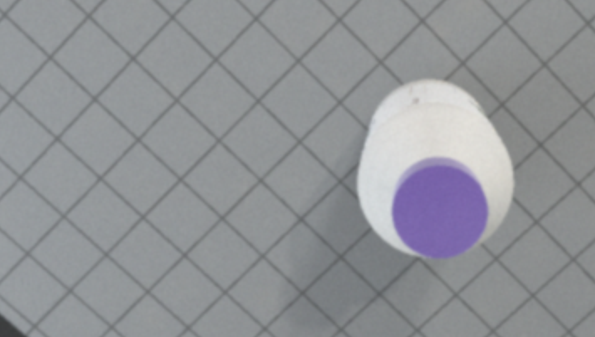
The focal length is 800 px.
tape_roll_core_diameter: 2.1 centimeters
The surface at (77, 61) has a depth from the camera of 37.5 centimeters.
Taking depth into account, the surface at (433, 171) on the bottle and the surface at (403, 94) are 8.9 centimeters apart.
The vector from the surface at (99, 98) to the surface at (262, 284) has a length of 11.3 centimeters.
